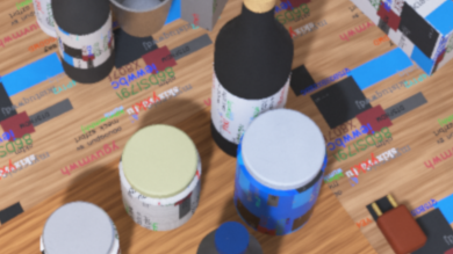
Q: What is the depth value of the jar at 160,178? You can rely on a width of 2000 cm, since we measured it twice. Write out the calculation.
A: 2000 cm can't be right, so I'll go by the picture.
Actual span: about 7.9 cm
Endpoints: (120, 177), (200, 177)
Span in the image = 200 - 120 = 80 px
Focal length: about 1280 px
Distance = focal length * actual span / span in the image = 1280 * 7.9 / 80 = 126.4 cm
